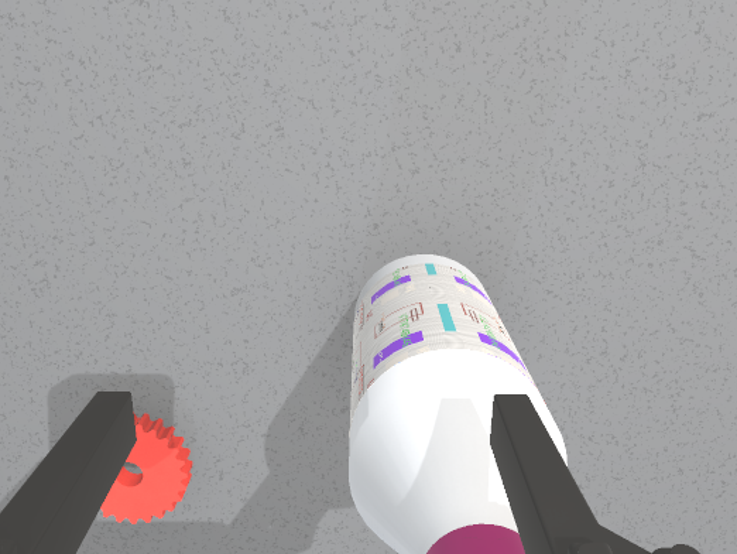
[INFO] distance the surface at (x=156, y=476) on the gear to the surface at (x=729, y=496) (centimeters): 30
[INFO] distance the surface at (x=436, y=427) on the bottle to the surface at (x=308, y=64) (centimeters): 17.5
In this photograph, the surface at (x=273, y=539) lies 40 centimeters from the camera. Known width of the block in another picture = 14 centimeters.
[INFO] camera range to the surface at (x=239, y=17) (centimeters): 30.8
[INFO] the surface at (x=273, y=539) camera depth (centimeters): 40
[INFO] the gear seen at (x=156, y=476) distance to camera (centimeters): 37.2
